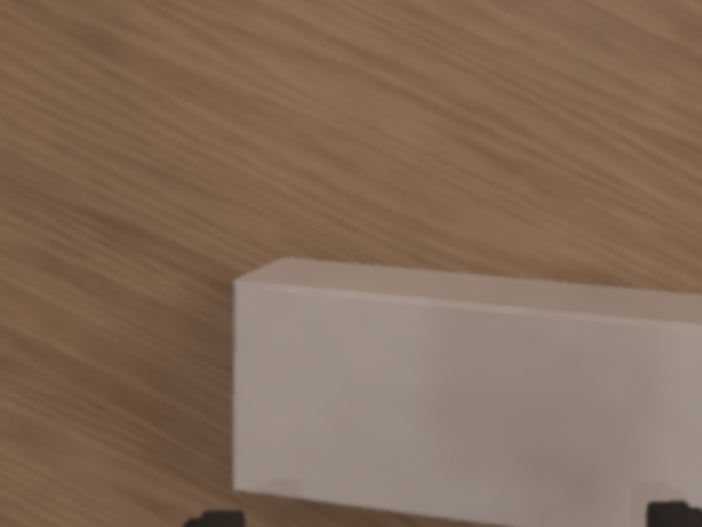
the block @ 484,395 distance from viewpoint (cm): 13.6
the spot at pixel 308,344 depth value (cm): 14.4
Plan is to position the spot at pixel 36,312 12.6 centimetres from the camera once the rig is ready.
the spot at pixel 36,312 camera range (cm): 19.5
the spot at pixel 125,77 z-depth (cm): 17.6
